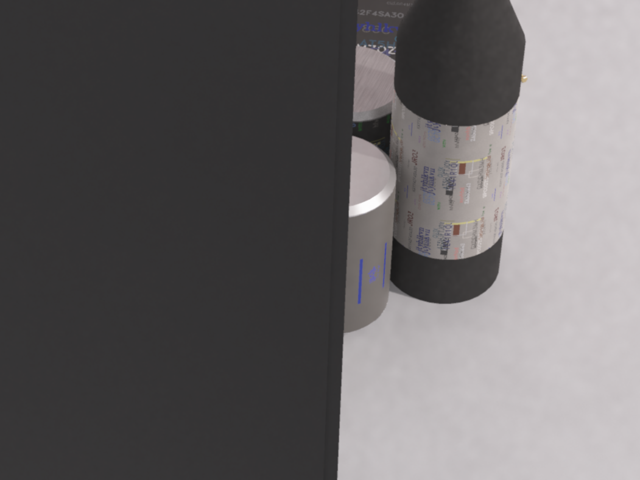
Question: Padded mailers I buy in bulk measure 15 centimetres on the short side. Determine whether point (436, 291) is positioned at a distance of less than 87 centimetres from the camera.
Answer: No.

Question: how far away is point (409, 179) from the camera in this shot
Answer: 123 centimetres.

